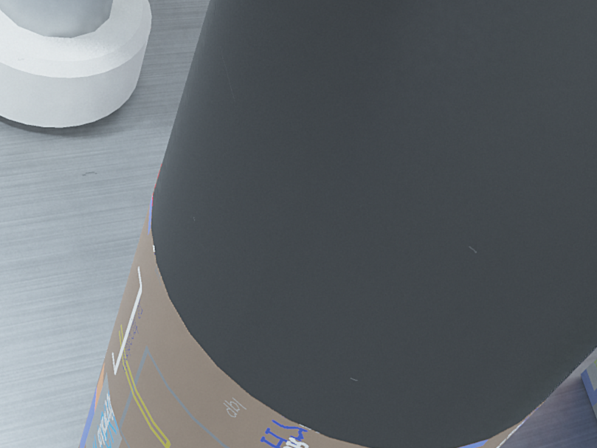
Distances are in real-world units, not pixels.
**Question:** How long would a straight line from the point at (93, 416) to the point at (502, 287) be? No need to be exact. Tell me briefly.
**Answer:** Roughly 0.14 m in a straight line.

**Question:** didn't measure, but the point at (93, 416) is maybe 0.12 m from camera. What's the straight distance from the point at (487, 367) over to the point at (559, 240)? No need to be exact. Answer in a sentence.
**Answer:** It's about 0.03 m.

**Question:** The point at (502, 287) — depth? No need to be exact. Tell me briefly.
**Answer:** Maybe 0.15 m.

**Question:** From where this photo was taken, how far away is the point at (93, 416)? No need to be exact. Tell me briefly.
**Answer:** Roughly 0.26 m.

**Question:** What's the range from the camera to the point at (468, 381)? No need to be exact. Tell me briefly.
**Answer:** Maybe 0.17 m.

